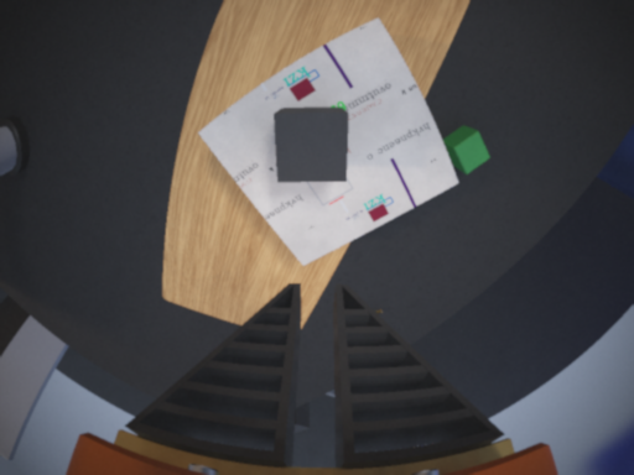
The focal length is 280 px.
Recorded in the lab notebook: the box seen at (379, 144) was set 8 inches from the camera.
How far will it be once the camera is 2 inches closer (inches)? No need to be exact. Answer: That would be 6 inches.
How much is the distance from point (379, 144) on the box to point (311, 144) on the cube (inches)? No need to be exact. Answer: I get 3 inches.
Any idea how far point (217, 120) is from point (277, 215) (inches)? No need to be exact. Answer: I get 4 inches.
